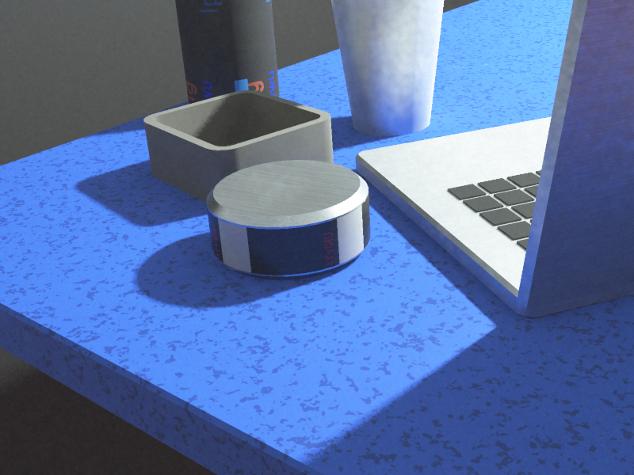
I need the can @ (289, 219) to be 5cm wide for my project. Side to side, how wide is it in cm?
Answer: 8.2 centimeters
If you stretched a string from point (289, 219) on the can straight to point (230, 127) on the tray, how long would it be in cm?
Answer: 21.3 centimeters
